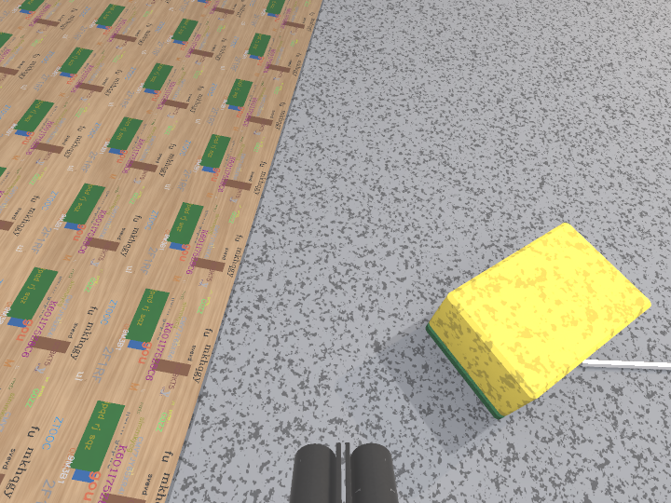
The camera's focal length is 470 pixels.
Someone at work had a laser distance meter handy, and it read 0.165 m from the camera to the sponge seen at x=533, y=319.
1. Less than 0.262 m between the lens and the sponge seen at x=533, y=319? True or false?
true
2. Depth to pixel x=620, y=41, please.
0.329 m
